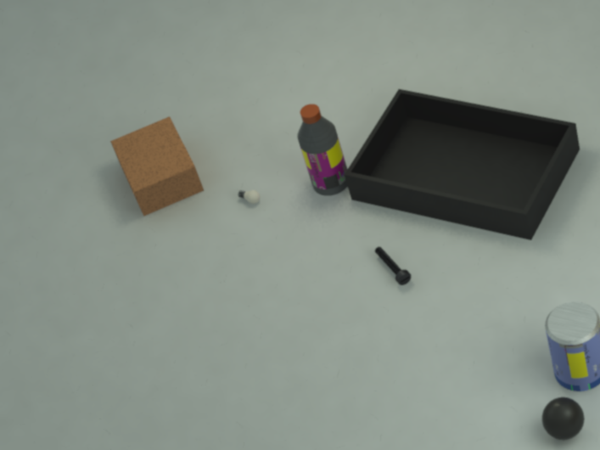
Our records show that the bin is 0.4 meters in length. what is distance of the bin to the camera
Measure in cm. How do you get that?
Physical size = 40.0 cm (your figure)
Opposite edges: (367, 139), (561, 183)
Size in the image = √((561 − 367)² + (183 − 139)²) = 199 px
Focal length ≈ 1780 px
Depth = focal length × physical size ÷ size in the image = 1780 × 40.0 ÷ 199 = 357.8 cm
